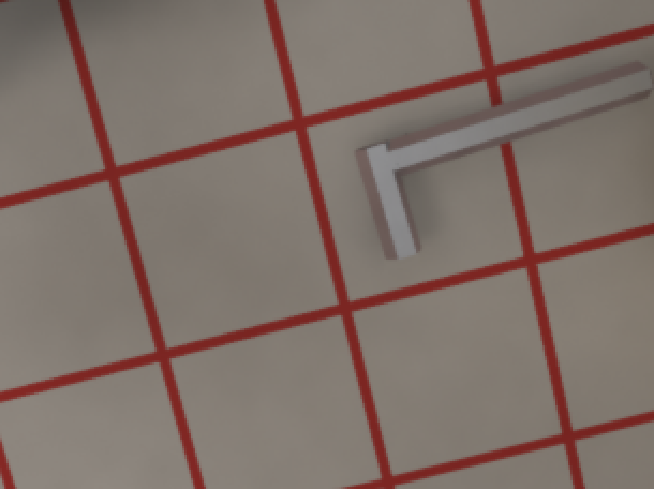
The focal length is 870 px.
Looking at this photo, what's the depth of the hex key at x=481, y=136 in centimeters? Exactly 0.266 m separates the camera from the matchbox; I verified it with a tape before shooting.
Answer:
23
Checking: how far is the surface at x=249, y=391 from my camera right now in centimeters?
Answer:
23.9
